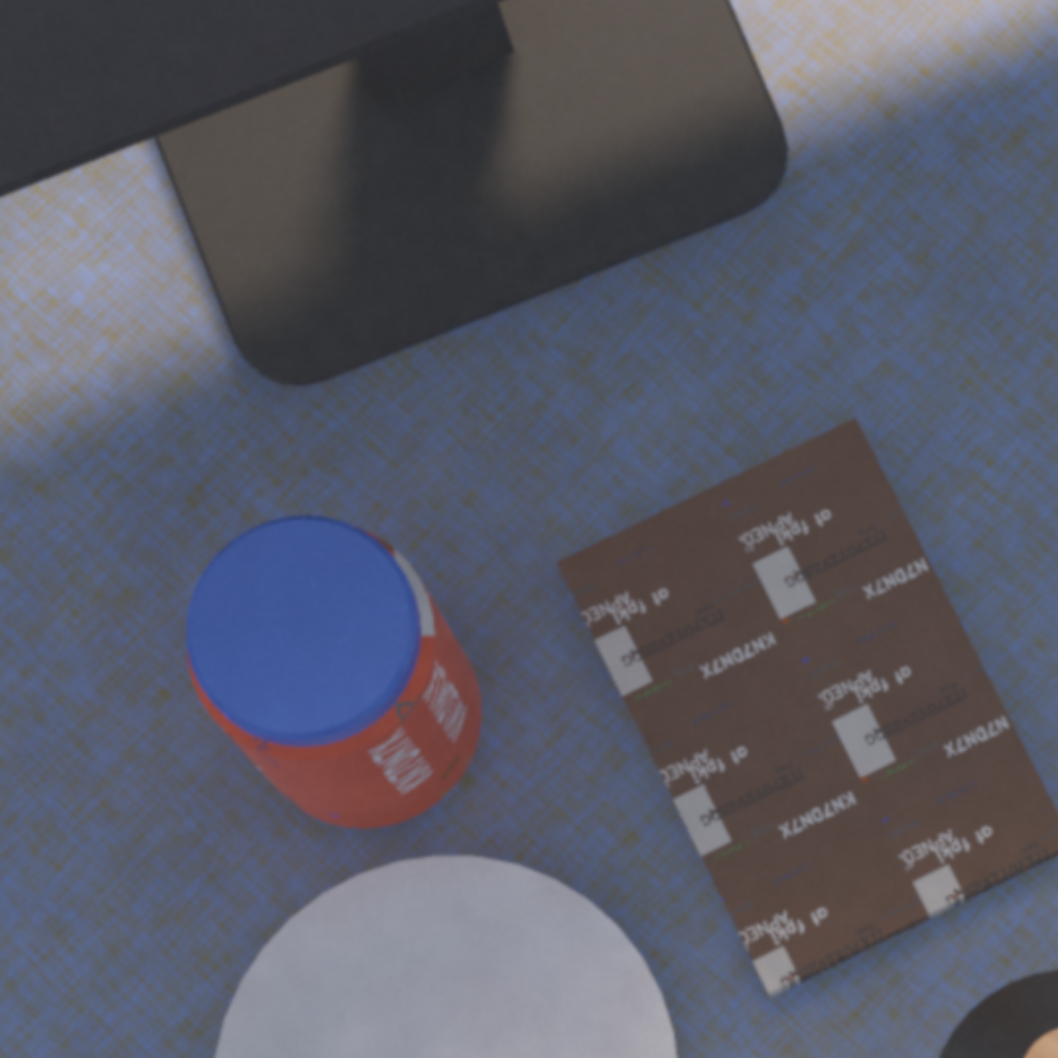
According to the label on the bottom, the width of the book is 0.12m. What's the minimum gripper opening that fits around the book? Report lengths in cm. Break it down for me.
Physical size = 12.0 cm (given)
No estimate is needed, so the answer is 12.0 cm.
